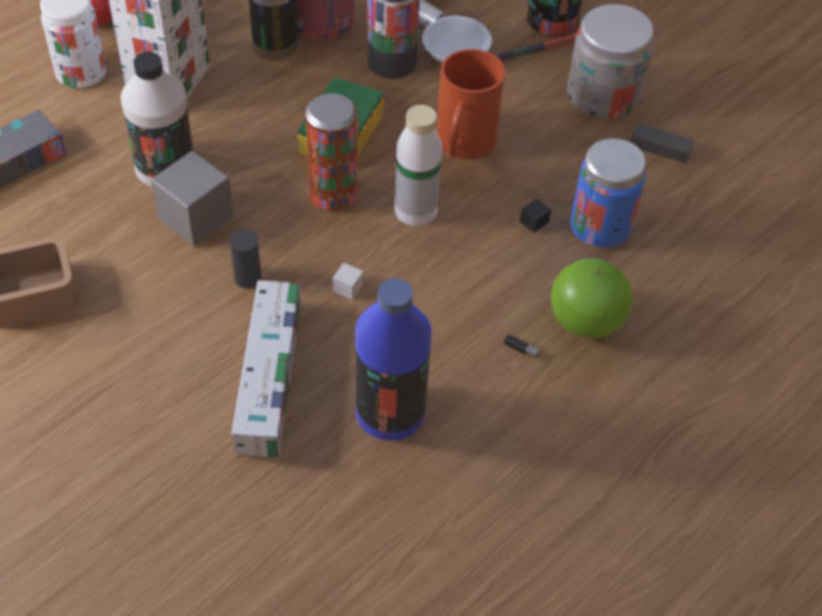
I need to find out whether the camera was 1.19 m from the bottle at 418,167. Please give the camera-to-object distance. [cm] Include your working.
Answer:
True span ≈ 4.4 cm
Opposite edges: (397, 164), (440, 166)
Span in the image = √((440 - 397)² + (166 - 164)²) = 43 px
Focal length ≈ 1270 px
Distance = focal length × true span / span in the image = 1270 × 4.4 / 43 = 130.0 cm
